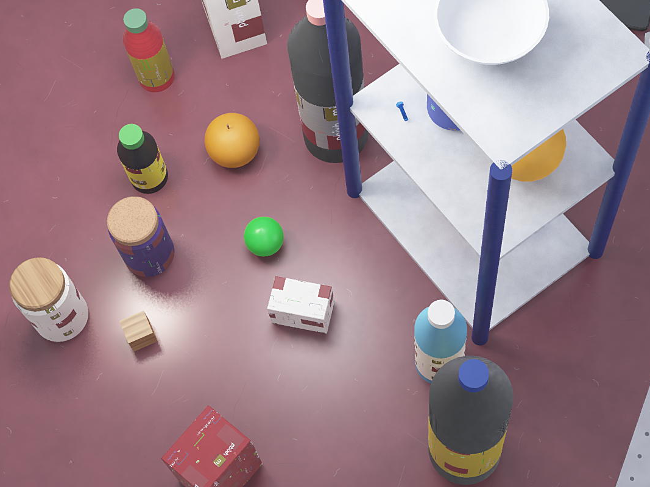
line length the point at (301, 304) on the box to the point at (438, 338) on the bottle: 0.2 m
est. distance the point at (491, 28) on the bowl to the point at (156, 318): 0.6 m
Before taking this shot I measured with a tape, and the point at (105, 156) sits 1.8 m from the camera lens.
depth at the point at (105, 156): 1.8 m
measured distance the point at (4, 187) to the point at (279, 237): 0.4 m
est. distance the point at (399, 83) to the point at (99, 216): 0.5 m
